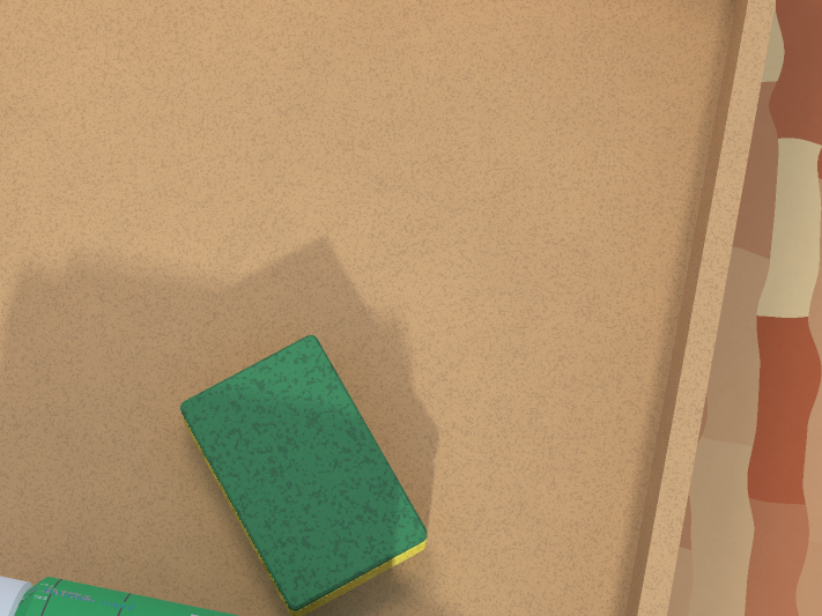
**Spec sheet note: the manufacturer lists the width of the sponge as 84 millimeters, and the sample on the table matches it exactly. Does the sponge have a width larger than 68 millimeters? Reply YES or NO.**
YES

